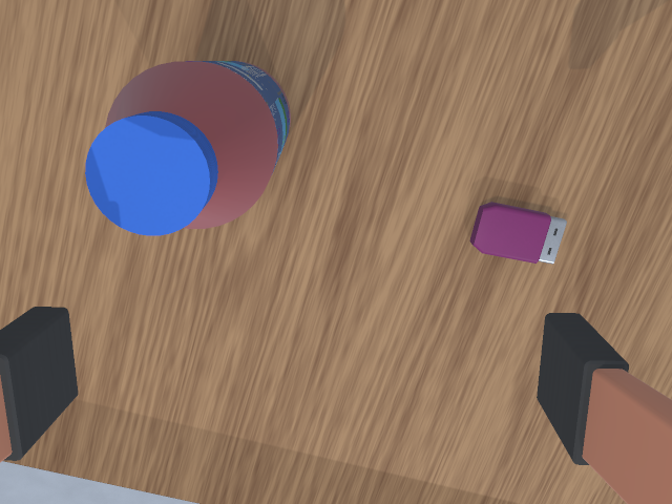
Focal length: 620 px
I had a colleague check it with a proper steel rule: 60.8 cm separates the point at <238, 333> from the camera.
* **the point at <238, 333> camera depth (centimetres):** 60.8
